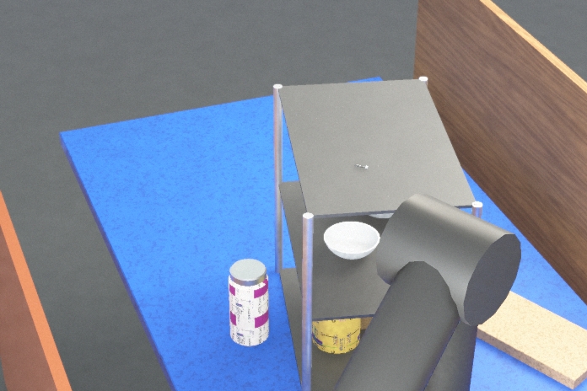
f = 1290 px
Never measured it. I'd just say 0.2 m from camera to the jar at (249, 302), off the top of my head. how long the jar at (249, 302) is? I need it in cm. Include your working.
Depth: about 217.2 cm
Endpoints: (247, 259), (249, 345)
Size in pixels = sqrt((249 - 247)^2 + (345 - 259)^2) = 86 px
Real size = depth * size in pixels / focal length = 217.2 * 86 / 1290 = 14.5 cm
